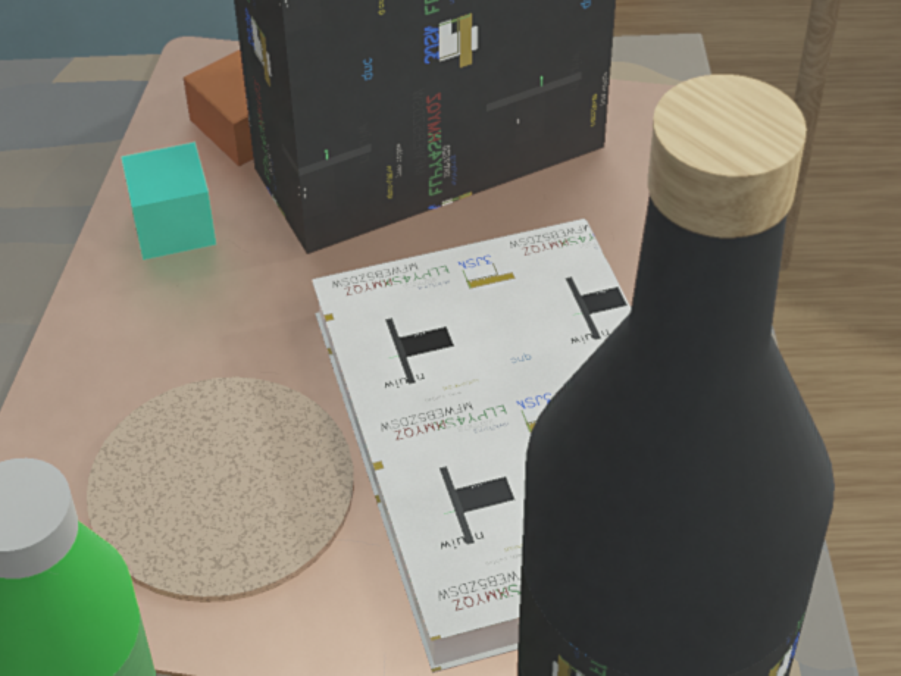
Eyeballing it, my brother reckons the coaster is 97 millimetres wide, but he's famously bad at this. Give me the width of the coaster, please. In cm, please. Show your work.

Depth ≈ 63.3 cm
Opposite edges: (87, 490), (353, 490)
Size in pixels = 353 − 87 = 266 px
Focal length ≈ 1680 px
Real size = depth × size in pixels ÷ focal length = 63.3 × 266 ÷ 1680 = 10.0 cm
